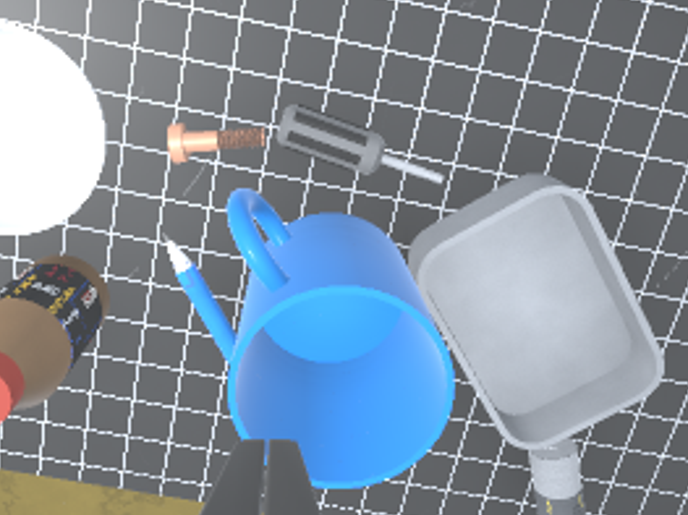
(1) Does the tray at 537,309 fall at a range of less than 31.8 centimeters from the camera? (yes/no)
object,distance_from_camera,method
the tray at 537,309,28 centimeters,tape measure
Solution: yes
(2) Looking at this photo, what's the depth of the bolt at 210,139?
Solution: 24.1 centimeters
